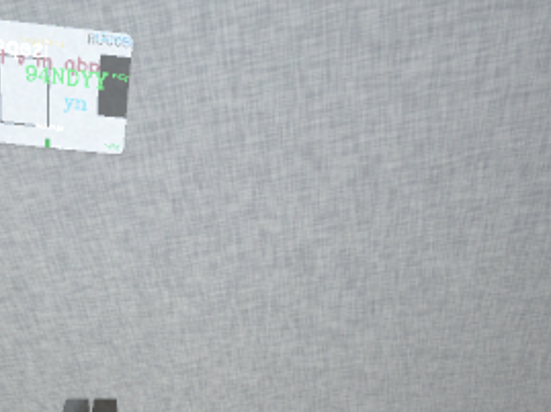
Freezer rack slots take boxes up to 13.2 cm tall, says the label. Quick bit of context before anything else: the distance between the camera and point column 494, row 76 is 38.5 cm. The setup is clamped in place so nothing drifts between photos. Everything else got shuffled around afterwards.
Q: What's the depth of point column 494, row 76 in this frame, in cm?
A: 38.5
